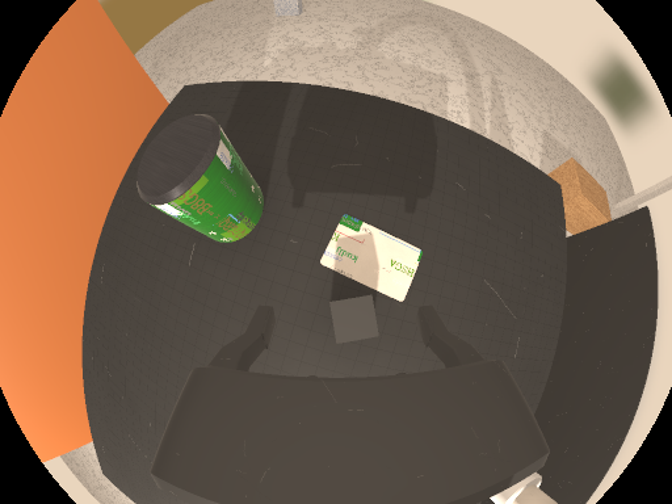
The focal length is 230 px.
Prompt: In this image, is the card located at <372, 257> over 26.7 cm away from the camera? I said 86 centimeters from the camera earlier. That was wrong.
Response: No.

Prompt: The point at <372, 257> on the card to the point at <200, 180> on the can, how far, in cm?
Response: 15.6 cm.

